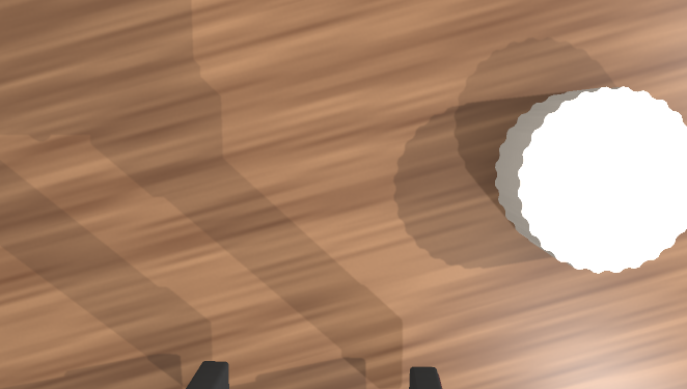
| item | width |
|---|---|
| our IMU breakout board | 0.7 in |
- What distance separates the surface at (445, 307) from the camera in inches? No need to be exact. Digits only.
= 5
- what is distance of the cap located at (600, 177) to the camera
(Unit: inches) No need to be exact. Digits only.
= 4
